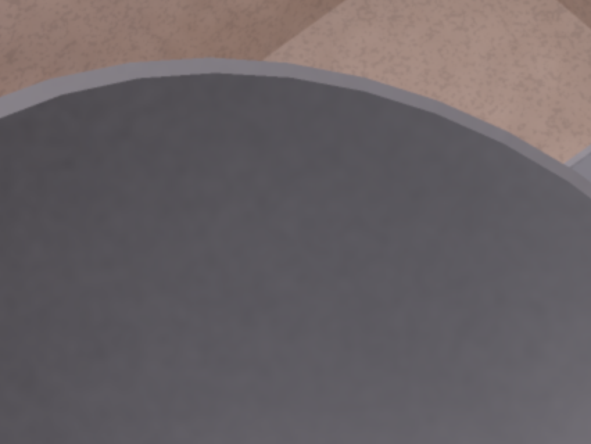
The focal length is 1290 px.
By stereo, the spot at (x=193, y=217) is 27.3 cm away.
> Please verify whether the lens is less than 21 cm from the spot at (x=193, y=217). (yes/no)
no
